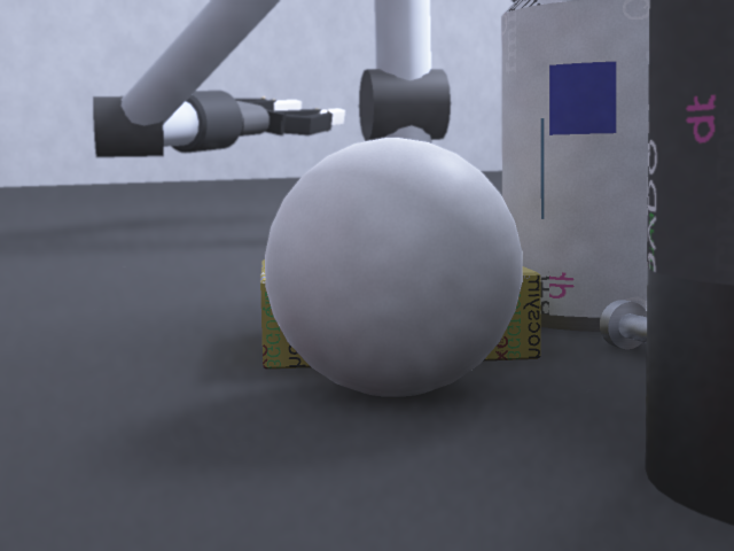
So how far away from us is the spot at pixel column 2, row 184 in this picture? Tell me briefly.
Estimated at 346.4 cm.
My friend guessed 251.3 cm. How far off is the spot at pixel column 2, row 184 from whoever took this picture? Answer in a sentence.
It's roughly 346.4 cm from the lens.
